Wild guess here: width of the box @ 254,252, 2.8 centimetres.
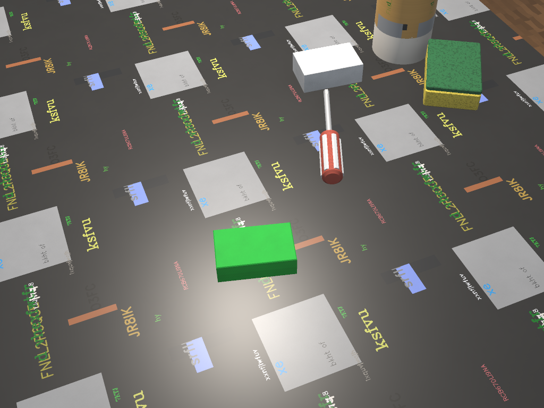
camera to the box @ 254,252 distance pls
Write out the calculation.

Real size ≈ 5.2 cm
Endpoints: (252, 226), (257, 277)
Apparent size = √((257 - 252)² + (277 - 226)²) = 51 px
Focal length ≈ 690 px
Distance = focal length · real size / apparent size = 690 · 5.2 / 51 = 70.4 cm
